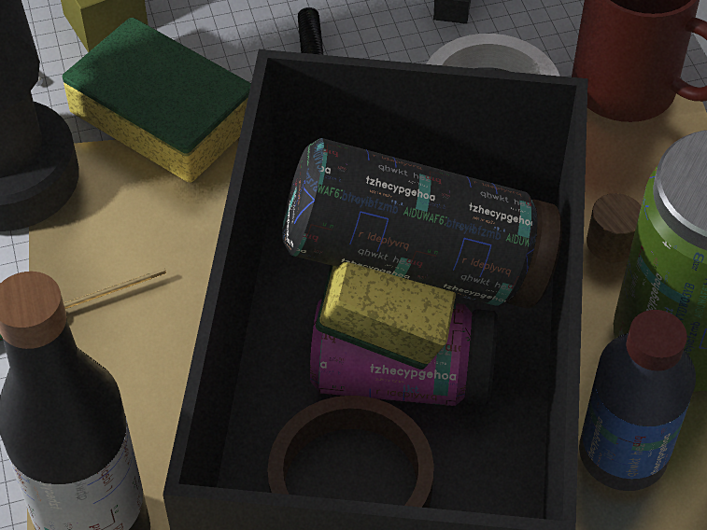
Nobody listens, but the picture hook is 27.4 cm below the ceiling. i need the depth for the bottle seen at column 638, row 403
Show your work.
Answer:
True size ≈ 5.2 cm
Edges: (592, 388), (685, 411)
Apparent size = √((685 - 592)² + (411 - 388)²) = 96 px
Focal length ≈ 1500 px
Depth = focal length · true size / apparent size = 1500 · 5.2 / 96 = 81.2 cm
